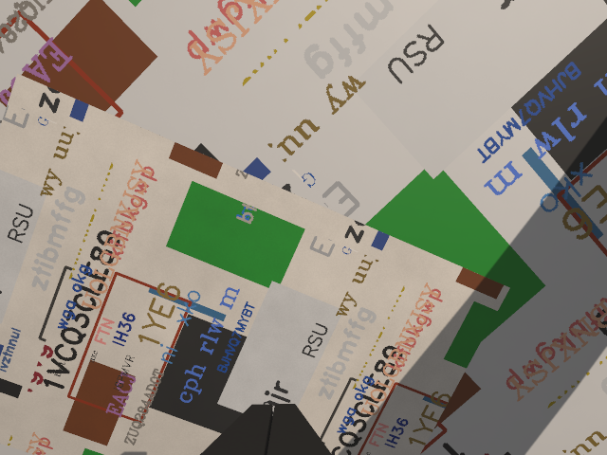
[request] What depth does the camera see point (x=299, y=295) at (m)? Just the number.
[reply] 0.274
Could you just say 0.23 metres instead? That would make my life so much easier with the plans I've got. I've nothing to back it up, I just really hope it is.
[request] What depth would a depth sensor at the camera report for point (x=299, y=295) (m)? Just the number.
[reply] 0.274
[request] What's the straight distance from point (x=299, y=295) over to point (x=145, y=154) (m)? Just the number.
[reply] 0.116
